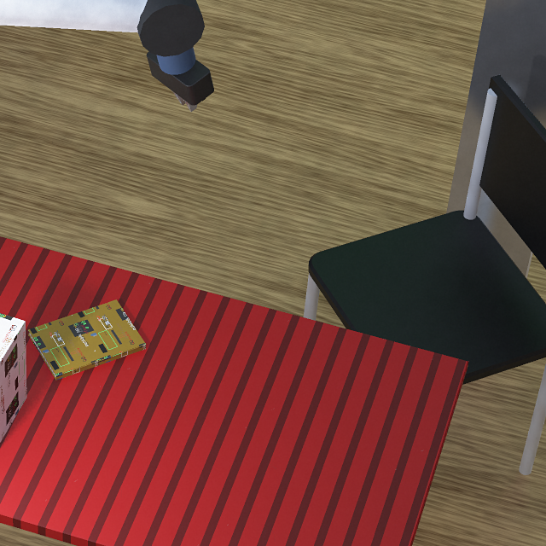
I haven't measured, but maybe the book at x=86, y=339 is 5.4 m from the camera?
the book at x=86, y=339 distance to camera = 3.7 m
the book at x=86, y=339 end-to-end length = 0.18 m
